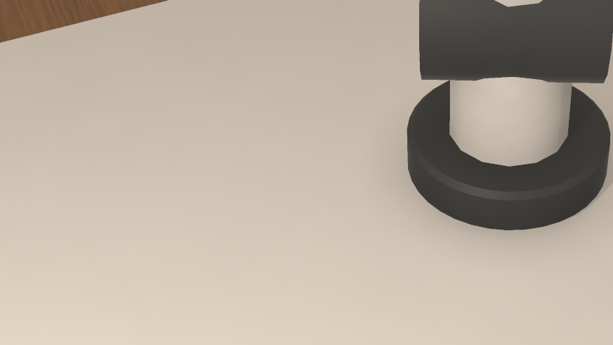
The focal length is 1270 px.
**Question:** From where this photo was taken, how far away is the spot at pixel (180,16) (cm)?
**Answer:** Estimated at 105.3 cm.

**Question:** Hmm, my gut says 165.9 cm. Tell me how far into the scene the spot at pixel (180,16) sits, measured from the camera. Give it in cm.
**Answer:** Approximately 105.3 cm.

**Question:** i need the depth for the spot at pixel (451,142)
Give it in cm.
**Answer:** 85.8 cm.

